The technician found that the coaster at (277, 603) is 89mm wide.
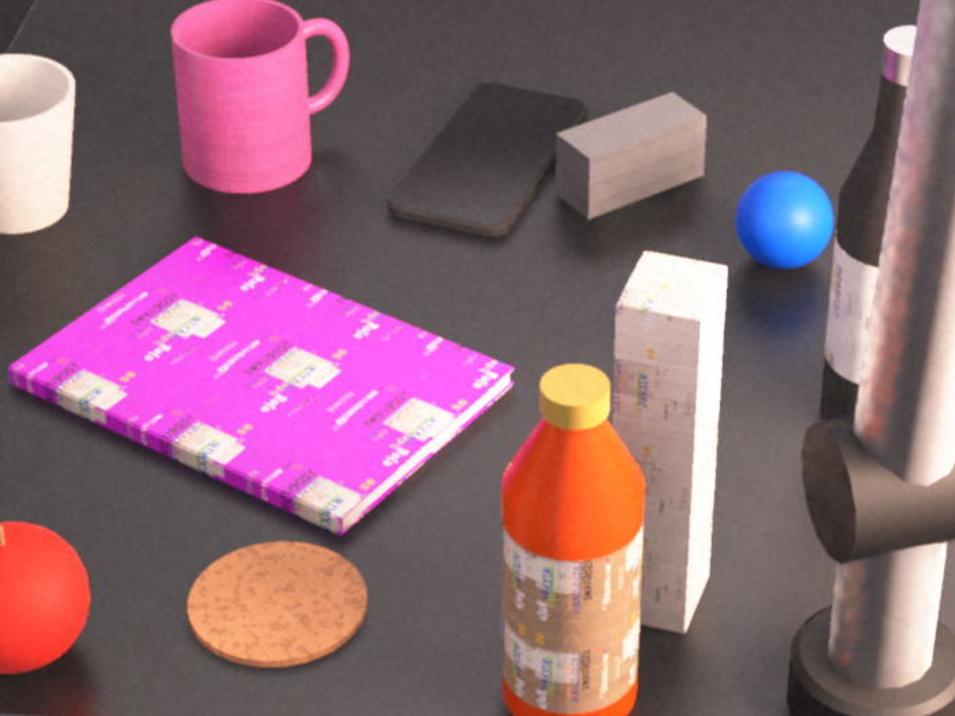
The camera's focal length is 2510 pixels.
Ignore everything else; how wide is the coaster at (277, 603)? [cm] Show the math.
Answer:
Actual span ≈ 8.9 cm (as stated)
So the width is 8.9 cm.
